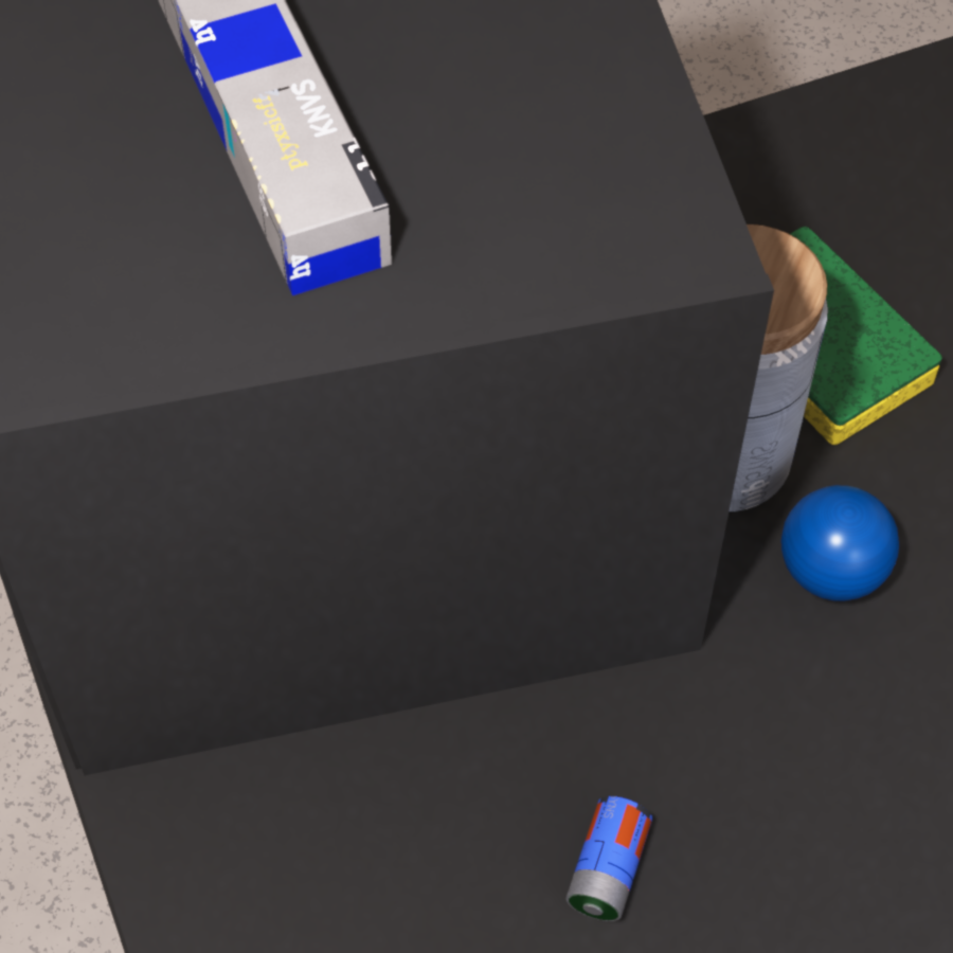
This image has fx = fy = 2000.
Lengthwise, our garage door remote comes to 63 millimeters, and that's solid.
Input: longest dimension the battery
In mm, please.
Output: 55 millimeters
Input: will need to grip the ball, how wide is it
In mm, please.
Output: 55 millimeters
